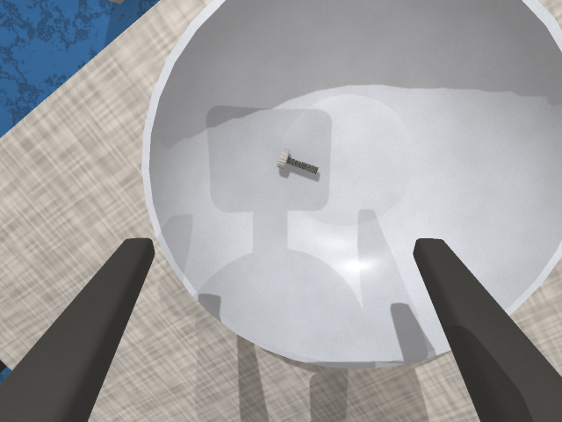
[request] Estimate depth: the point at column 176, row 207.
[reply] About 16.7 cm
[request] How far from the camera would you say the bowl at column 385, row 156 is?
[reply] About 18.7 cm
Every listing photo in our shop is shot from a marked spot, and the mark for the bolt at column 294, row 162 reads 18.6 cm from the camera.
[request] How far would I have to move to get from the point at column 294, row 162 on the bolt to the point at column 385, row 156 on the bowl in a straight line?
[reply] About 4.4 cm
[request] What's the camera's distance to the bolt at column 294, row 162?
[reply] 18.6 cm
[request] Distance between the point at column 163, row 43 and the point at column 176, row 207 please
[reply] About 8.1 cm
